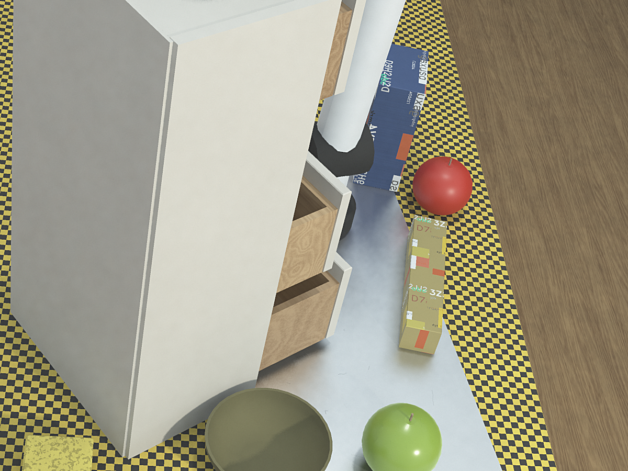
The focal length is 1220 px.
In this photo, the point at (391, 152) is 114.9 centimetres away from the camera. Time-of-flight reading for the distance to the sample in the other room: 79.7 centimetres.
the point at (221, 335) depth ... 87.6 centimetres
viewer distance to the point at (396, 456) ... 89.5 centimetres
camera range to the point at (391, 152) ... 114.9 centimetres
